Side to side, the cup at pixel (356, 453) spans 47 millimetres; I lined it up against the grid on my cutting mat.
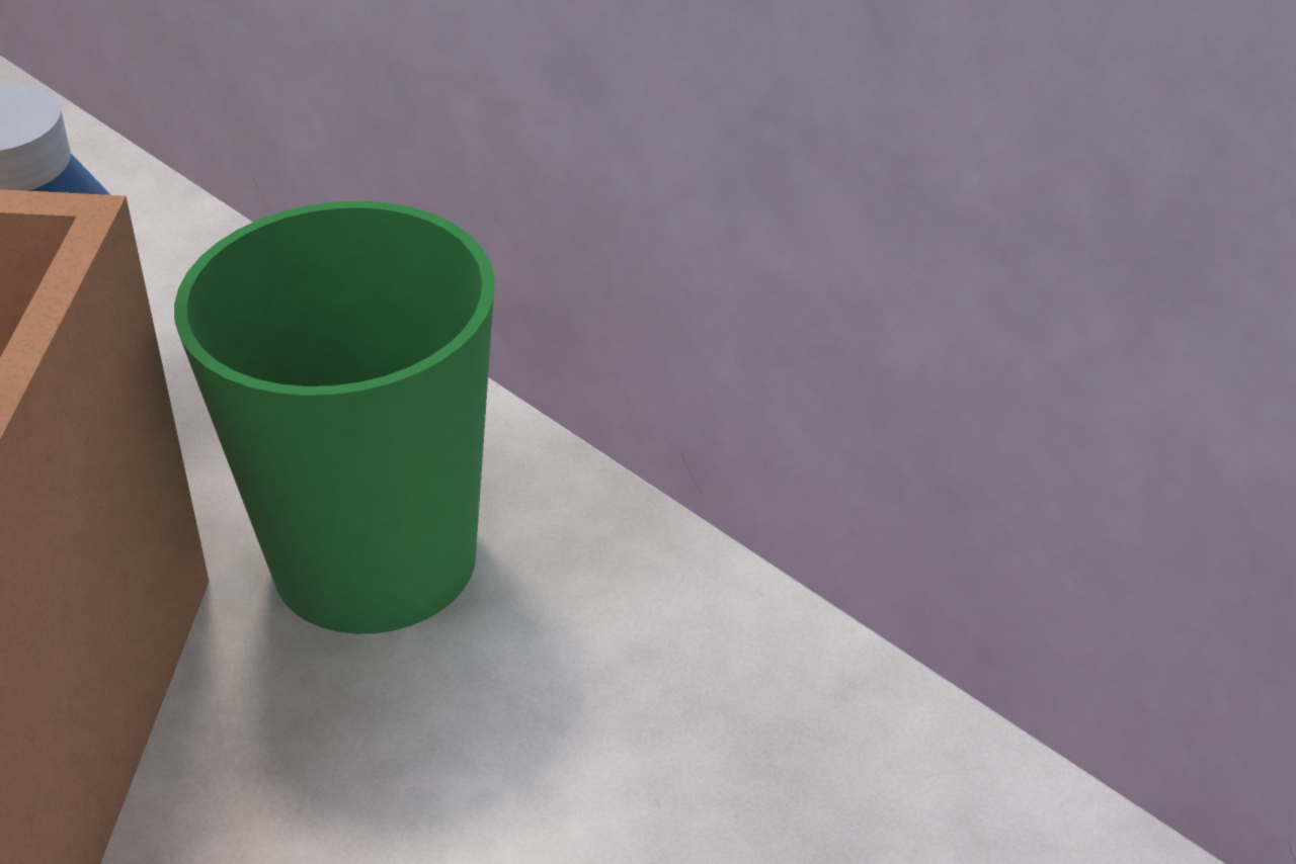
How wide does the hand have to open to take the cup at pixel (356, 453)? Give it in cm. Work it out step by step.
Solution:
Physical size = 4.7 cm (given)
There's nothing to calculate: the width is 4.7 cm.
